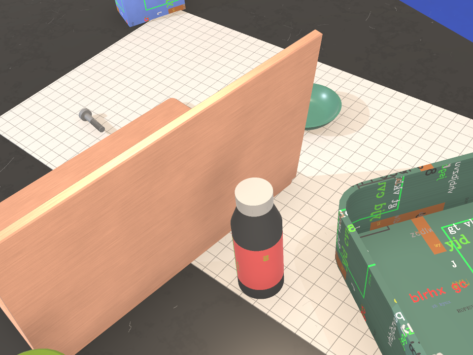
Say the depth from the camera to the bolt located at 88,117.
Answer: About 71 centimetres.
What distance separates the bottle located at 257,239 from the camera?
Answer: About 45.9 centimetres.
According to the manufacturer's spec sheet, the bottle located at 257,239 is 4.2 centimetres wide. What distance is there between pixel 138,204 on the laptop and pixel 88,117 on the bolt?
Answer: Straight line: 33.1 centimetres.
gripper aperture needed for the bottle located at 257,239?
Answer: 4.2 centimetres
